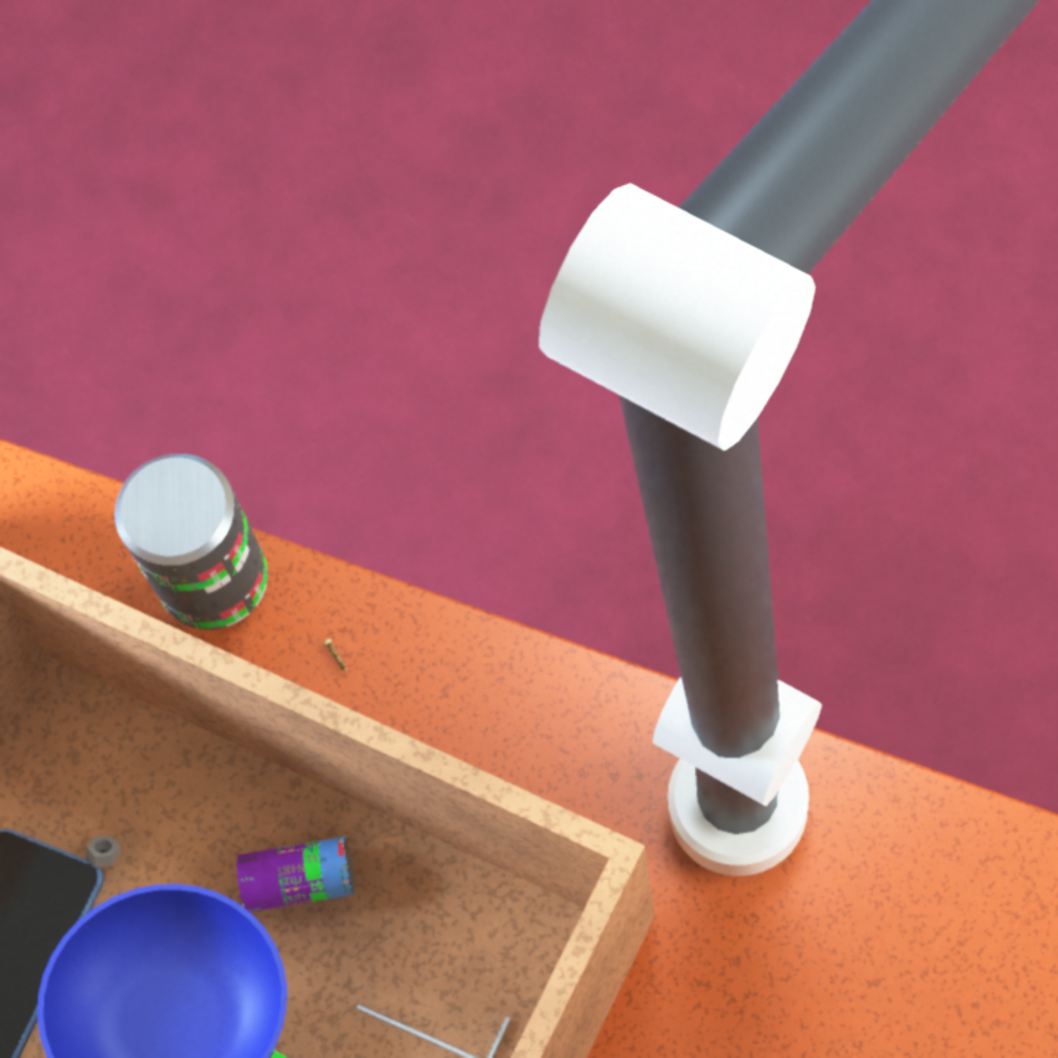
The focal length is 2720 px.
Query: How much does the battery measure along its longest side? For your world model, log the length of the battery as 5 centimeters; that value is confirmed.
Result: 5 centimeters.
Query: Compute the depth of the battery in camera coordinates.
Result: 119 centimeters.
